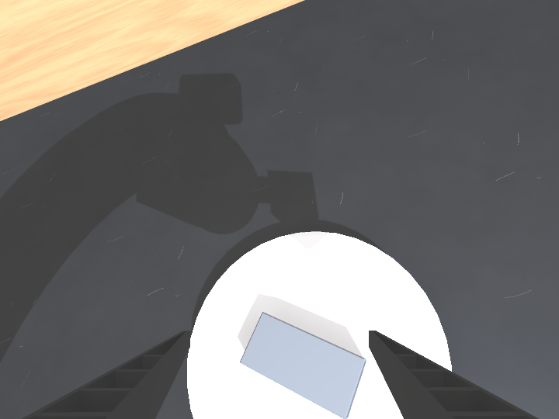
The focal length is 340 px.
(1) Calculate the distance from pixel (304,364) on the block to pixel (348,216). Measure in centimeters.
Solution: 12.4 centimetres.
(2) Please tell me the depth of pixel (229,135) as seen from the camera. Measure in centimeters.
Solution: 36 centimetres.
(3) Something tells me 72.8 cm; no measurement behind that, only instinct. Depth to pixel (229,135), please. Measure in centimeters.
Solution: 36 centimetres.
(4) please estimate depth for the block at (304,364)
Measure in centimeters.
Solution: 21.1 centimetres.
